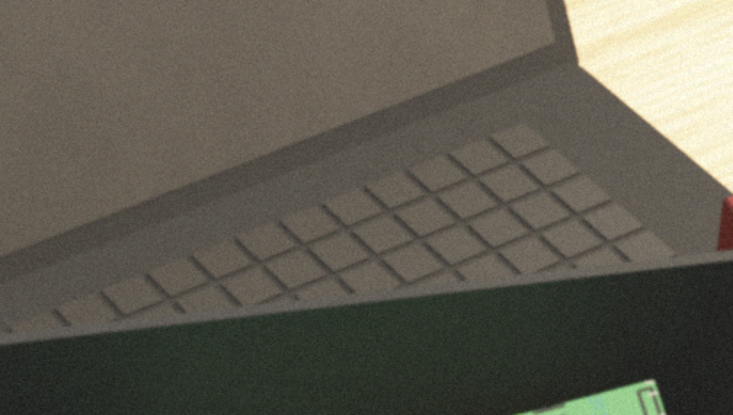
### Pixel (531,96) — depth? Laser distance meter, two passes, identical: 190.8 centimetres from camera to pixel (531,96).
190.8 centimetres

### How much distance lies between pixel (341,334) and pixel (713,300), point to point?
13.4 centimetres

